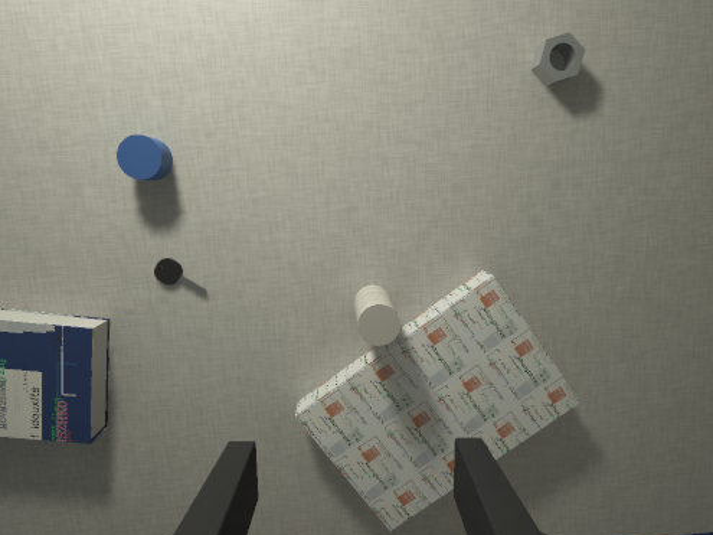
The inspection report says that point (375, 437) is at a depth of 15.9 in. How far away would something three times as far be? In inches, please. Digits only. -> 47.7
